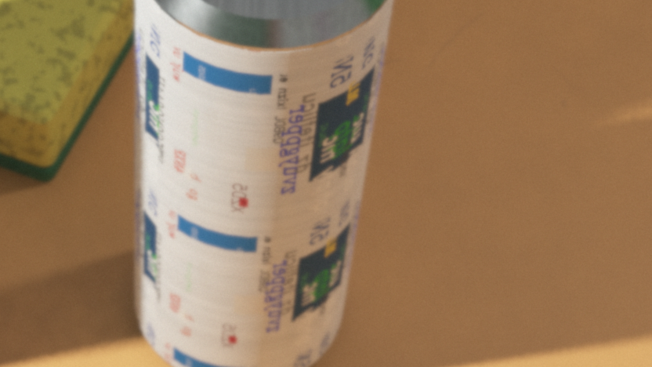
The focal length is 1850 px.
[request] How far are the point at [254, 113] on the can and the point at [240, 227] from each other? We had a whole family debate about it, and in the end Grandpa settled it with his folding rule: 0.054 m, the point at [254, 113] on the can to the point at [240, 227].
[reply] 0.054 m
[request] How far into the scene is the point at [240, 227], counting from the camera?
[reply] Approx. 0.554 m
